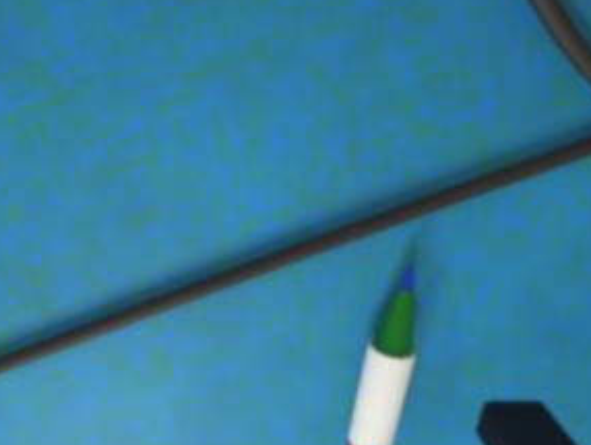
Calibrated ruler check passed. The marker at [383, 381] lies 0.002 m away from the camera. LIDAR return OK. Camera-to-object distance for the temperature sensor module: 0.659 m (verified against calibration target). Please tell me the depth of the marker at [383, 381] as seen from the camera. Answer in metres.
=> It looks closer to 0.21 m, so I'd double-check that 0.002 m.
